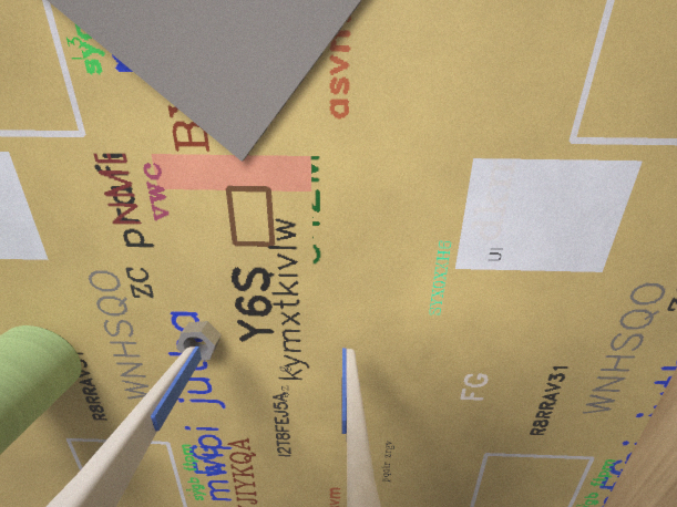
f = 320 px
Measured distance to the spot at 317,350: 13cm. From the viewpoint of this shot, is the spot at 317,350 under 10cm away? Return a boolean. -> false
